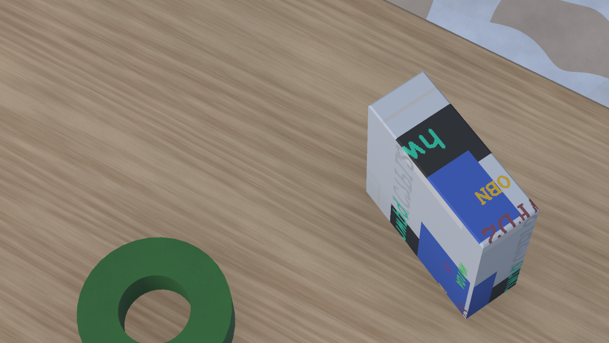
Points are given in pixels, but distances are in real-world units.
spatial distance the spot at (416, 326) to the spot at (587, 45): 32 inches
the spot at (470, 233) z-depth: 21 inches
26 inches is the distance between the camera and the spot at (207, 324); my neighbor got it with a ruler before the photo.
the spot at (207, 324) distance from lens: 26 inches
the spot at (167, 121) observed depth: 29 inches
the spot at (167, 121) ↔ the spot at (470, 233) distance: 8 inches
